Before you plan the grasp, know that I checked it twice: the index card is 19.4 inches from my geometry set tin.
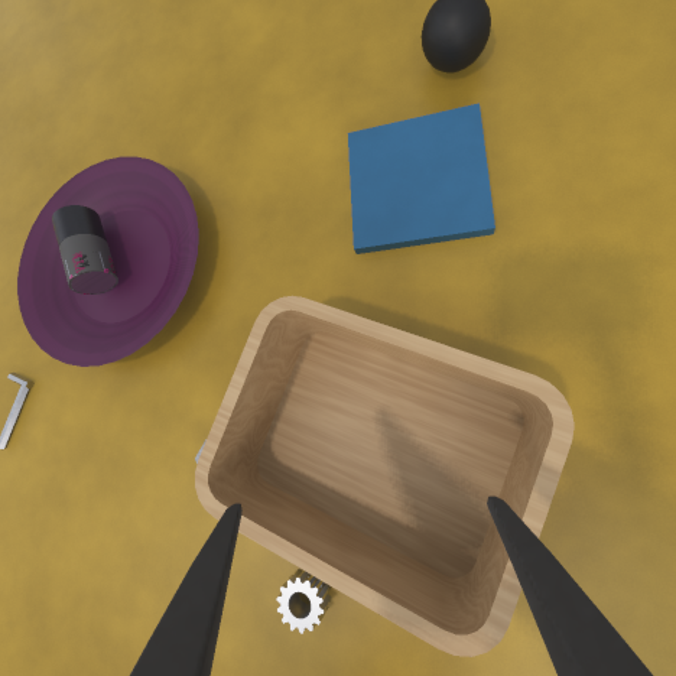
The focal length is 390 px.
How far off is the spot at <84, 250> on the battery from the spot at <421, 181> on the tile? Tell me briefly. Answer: They're about 9.6 inches apart.
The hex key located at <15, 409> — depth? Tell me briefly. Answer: That's 12.1 inches.
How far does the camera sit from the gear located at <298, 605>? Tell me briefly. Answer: Roughly 8.9 inches from the viewpoint.
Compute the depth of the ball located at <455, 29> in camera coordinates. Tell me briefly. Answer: Somewhere near 9.3 inches.
